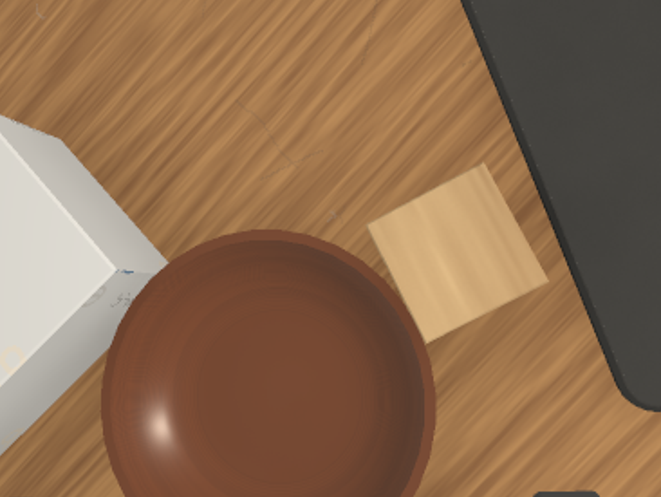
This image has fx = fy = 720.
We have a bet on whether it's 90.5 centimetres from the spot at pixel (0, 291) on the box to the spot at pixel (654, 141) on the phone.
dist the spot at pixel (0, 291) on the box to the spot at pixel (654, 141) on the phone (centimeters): 18.5
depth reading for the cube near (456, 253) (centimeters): 18.1
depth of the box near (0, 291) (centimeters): 19.8
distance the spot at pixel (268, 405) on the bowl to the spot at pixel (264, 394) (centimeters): 0.3
